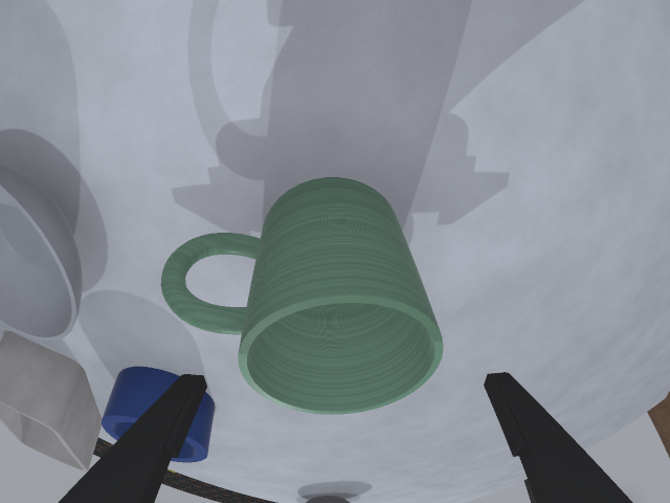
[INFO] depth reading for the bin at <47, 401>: 19.4 cm
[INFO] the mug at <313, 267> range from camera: 10.3 cm
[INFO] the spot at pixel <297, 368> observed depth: 14.5 cm
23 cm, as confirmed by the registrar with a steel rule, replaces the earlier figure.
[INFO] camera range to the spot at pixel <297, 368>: 23 cm
